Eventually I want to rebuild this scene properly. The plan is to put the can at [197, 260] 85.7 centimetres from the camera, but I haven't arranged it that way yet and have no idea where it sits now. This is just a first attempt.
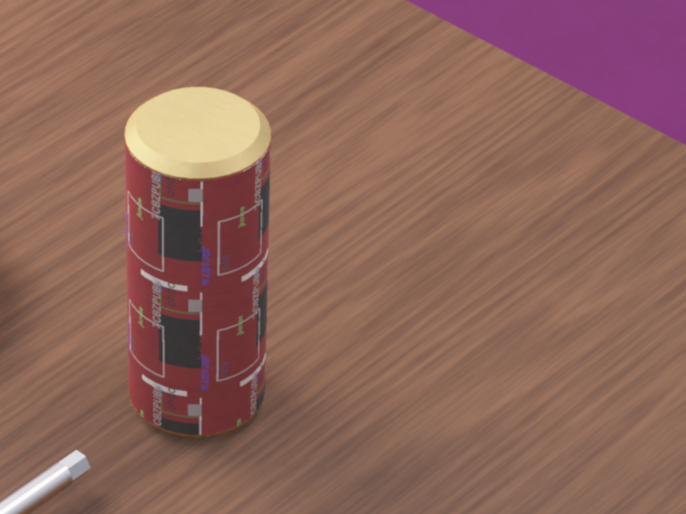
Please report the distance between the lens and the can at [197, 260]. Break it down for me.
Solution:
Real size ≈ 5.2 cm
Opposite edges: (126, 261), (268, 261)
Apparent size = 268 - 126 = 142 px
Focal length ≈ 3190 px
Distance = focal length · real size / apparent size = 3190 · 5.2 / 142 = 116.8 cm
